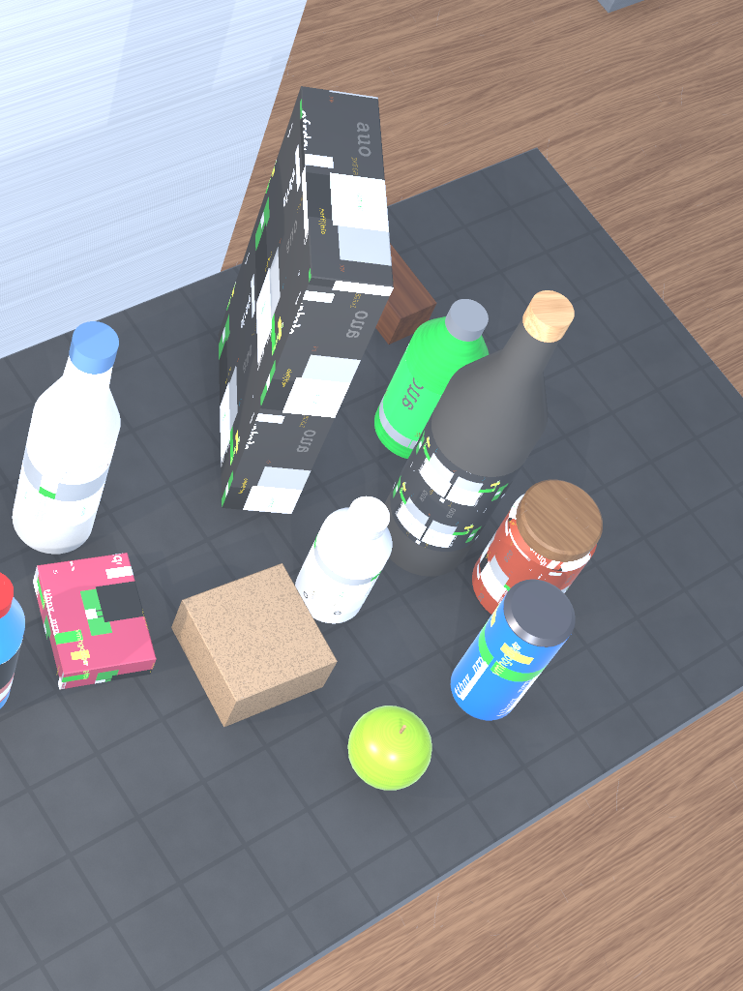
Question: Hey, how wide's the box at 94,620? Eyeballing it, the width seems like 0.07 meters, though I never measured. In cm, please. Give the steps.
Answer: Distance ≈ 132.2 cm
Edges: (46, 631), (142, 608)
Size in pixels = √((142 − 46)² + (631 − 608)²) = 99 px
Focal length ≈ 1850 px
Physical size = distance × size in pixels ÷ focal length = 132.2 × 99 ÷ 1850 = 7.1 cm
